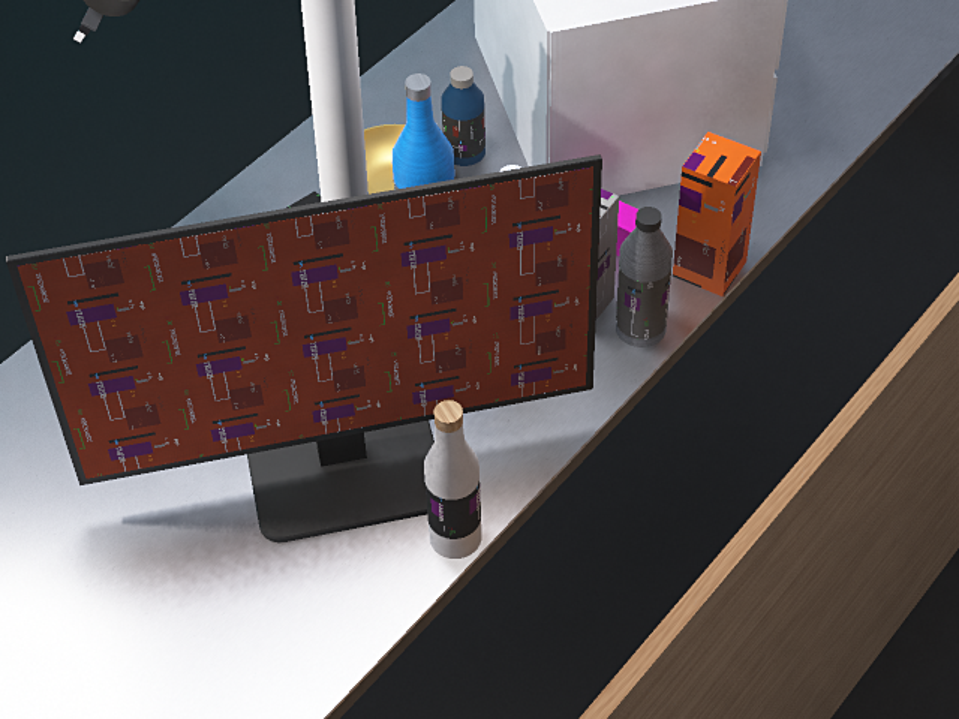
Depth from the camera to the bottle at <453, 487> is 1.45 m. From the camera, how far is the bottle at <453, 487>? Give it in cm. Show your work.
Distance ~ 145.0 cm (from the question)
There's nothing to calculate: the depth is 145.0 cm.
